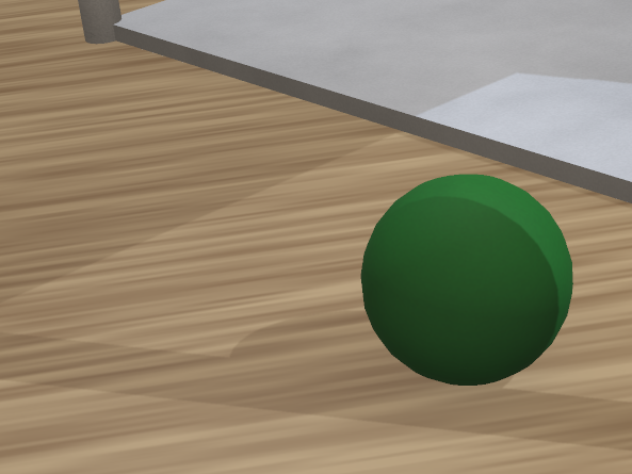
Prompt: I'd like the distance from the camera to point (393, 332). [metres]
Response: 0.315m.

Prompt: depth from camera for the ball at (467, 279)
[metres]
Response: 0.304m.

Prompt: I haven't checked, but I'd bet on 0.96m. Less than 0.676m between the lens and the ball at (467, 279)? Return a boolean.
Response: True

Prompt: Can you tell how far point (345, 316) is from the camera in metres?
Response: 0.363m.

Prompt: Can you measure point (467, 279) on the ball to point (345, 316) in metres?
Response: 0.063m.

